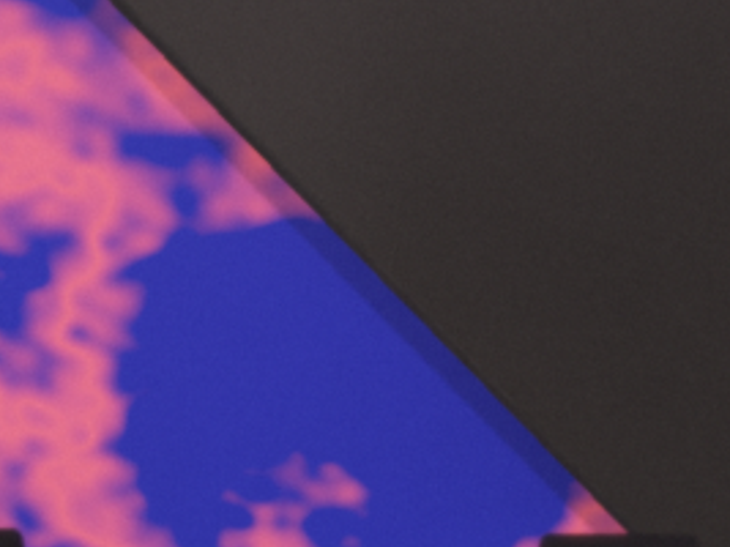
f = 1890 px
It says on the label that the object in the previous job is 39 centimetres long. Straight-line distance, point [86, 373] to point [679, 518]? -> 7 centimetres
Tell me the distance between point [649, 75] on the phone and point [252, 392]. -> 6.2 centimetres
